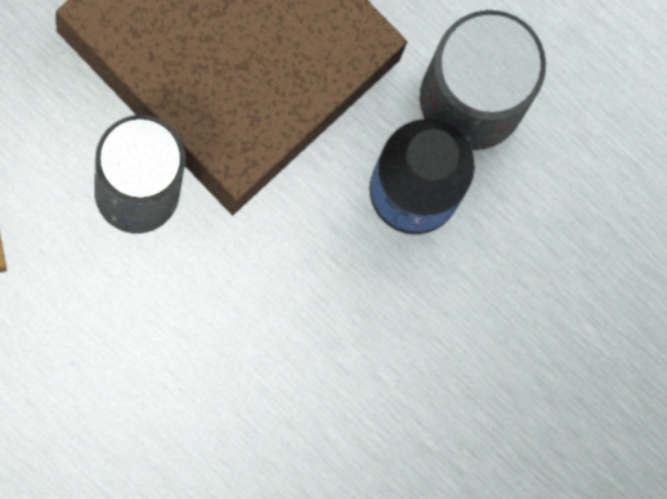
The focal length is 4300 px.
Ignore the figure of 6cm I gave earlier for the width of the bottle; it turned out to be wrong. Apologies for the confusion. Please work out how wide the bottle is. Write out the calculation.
Distance ≈ 254.9 cm
Opposite edges: (379, 155), (463, 197)
Size in pixels = sqrt((463 - 379)^2 + (197 - 155)^2) = 94 px
Physical size = distance * size in pixels / focal length = 254.9 * 94 / 4300 = 5.6 cm
